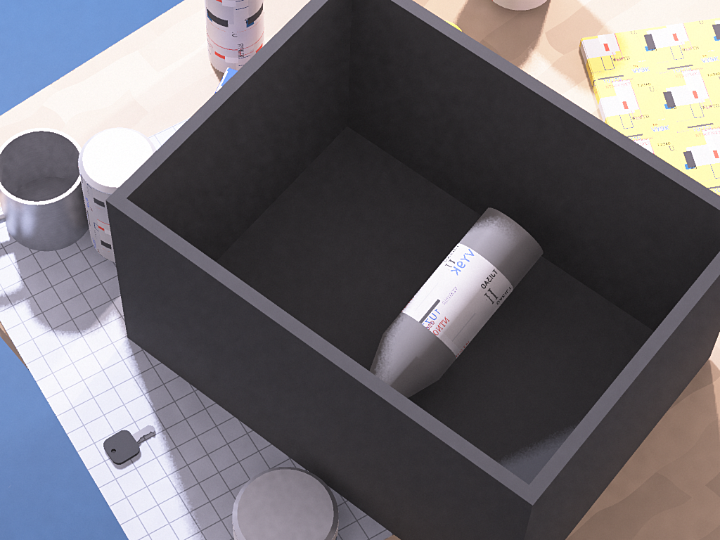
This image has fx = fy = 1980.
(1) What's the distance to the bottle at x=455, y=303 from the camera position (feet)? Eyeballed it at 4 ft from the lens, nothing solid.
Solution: 5.3 ft
